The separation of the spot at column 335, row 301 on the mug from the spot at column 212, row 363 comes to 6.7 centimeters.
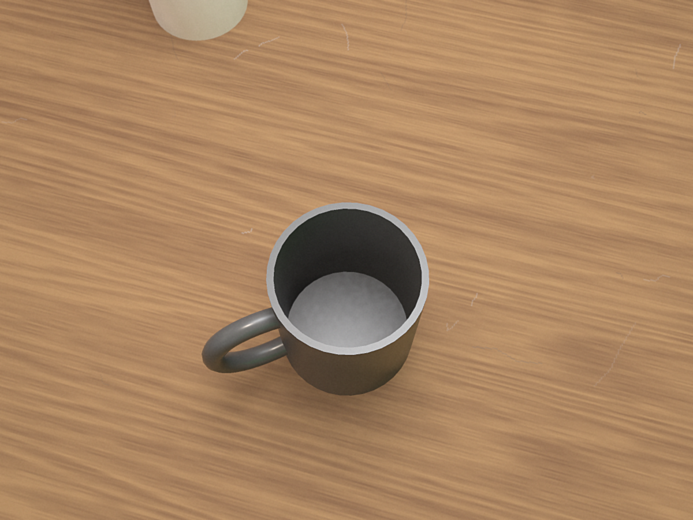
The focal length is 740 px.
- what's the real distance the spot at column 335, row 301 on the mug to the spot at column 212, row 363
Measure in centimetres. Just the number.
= 6.7
